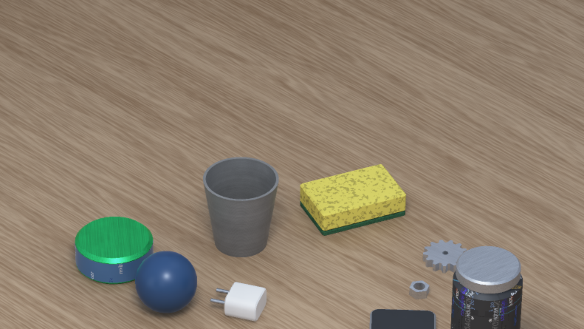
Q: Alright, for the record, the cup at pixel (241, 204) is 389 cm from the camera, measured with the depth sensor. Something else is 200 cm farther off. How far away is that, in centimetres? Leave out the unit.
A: 589
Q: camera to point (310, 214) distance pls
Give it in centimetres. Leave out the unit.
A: 400
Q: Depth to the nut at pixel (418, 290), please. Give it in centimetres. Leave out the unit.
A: 388
